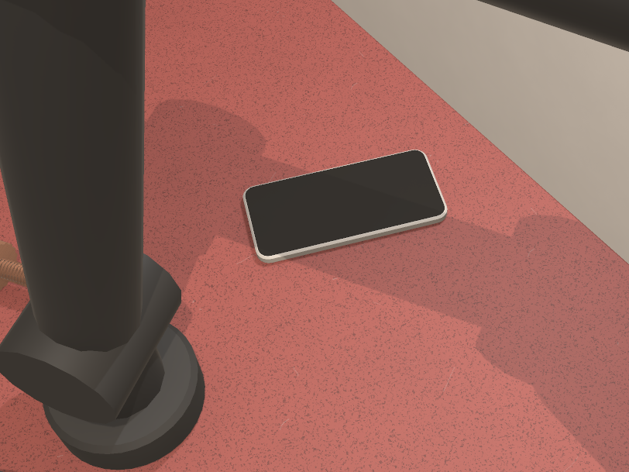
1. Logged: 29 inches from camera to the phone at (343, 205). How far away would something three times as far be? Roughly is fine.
It works out to 87 inches.
